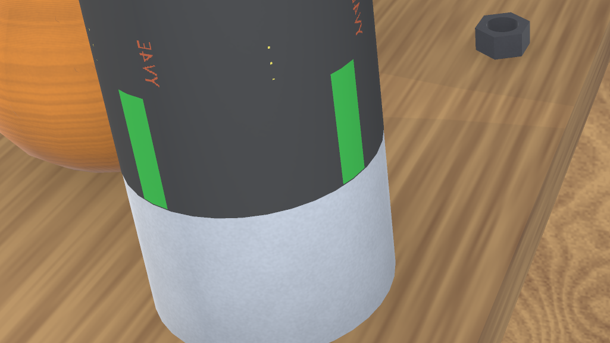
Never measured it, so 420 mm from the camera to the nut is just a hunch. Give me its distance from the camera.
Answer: about 349 mm
